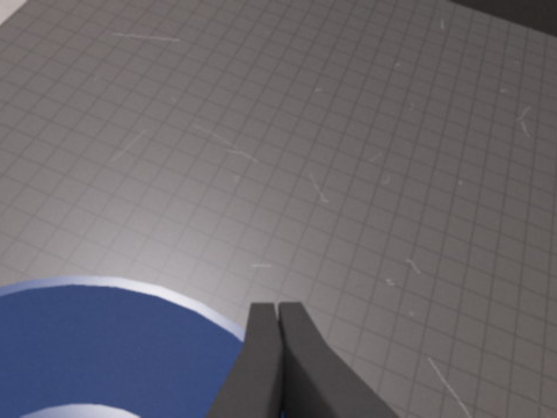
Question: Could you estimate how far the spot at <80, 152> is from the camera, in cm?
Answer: 21

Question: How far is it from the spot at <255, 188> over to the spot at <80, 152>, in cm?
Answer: 8

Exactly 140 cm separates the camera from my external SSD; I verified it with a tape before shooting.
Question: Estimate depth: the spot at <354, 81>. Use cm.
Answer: 26

